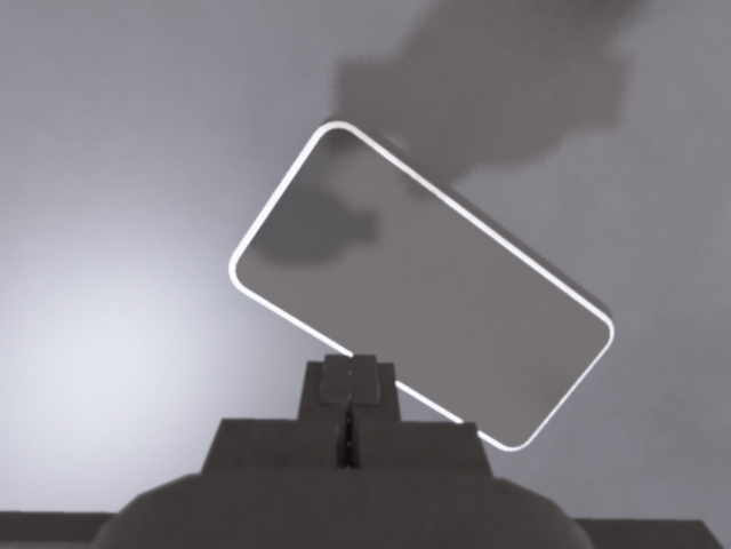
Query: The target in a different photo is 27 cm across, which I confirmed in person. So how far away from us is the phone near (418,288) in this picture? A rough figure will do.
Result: 21 cm
